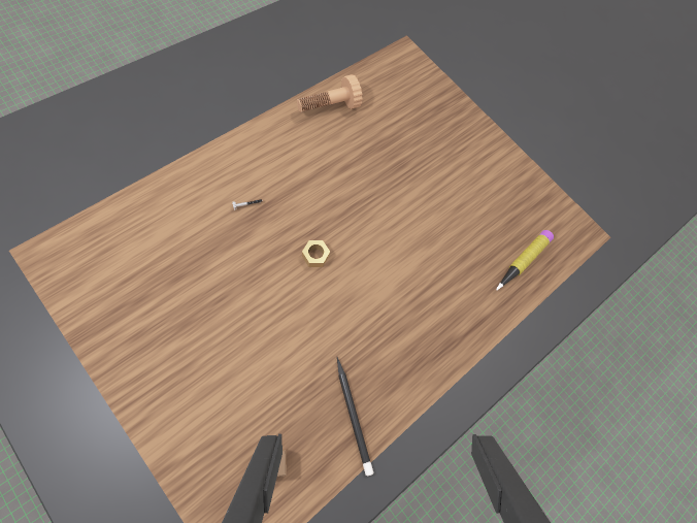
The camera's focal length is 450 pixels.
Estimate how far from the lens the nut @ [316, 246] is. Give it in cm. 48.3
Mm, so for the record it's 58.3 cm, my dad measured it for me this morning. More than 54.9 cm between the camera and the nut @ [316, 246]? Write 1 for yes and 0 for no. 1
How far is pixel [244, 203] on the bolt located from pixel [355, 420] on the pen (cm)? 30.8
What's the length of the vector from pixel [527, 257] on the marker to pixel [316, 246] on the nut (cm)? 28.8
